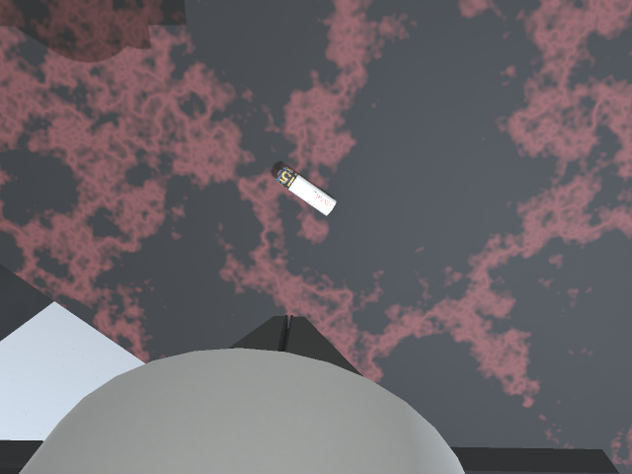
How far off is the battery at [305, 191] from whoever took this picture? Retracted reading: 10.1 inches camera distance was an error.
15.1 inches

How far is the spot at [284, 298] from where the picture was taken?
16.8 inches

